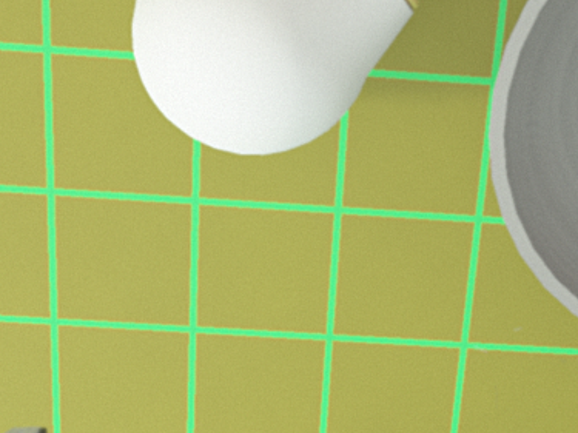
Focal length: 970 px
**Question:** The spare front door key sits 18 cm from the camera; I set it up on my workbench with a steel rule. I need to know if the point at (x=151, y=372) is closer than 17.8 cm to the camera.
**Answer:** No

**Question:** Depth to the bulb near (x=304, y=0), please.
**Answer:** Approx. 17.6 cm

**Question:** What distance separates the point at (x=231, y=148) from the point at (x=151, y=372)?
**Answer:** Approx. 8.3 cm

